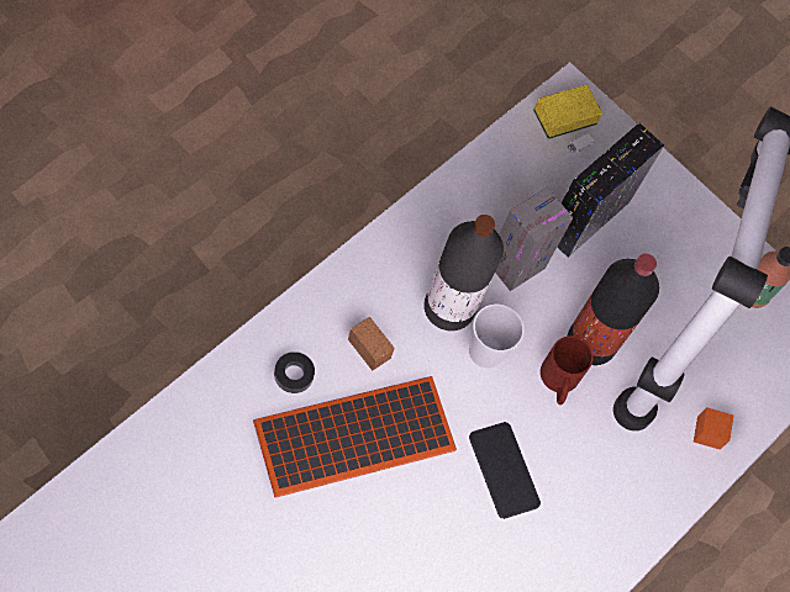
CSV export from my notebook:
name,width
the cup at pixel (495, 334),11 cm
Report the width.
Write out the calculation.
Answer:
Physical size = 11.0 cm (as stated)
There's nothing to calculate: the width is 11.0 cm.
